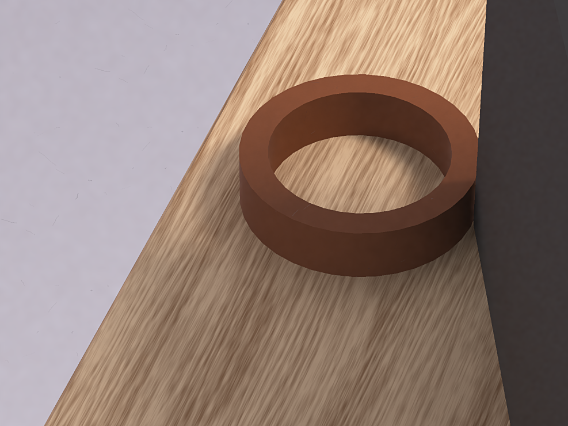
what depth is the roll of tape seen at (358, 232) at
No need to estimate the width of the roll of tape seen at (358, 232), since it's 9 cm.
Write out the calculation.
Actual span = 9.0 cm, as given
Edge pixels: (239, 175), (475, 175)
Span in the image = 475 - 239 = 236 px
Focal length ≈ 2790 px
Distance = focal length × actual span / span in the image = 2790 × 9.0 / 236 = 106.4 cm
